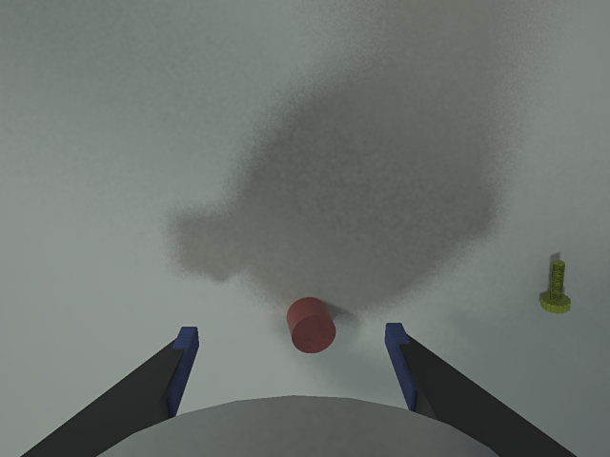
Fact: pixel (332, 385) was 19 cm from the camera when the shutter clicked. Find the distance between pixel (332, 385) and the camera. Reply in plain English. The distance between the lens and pixel (332, 385) is 19 cm.
